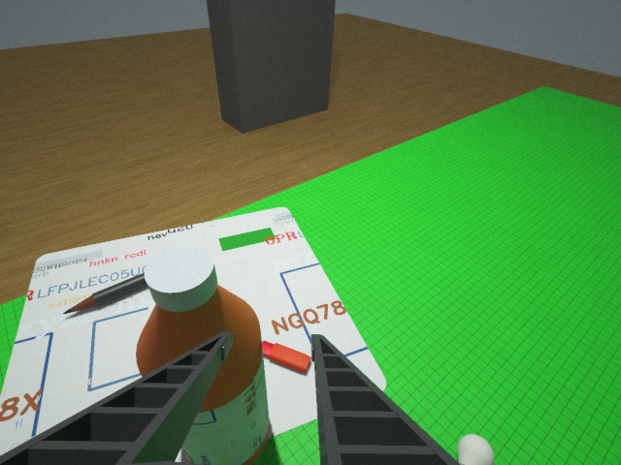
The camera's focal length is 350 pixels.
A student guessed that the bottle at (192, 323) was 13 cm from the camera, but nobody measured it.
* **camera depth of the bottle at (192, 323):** 16.3 cm
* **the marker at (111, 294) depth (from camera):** 35.9 cm
